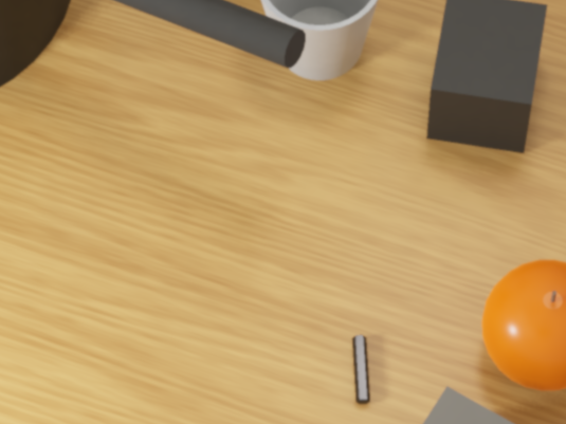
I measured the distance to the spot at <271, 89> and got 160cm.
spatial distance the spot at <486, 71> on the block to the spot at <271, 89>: 15cm
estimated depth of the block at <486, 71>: 153cm
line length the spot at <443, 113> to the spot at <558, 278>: 15cm
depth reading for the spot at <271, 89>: 160cm
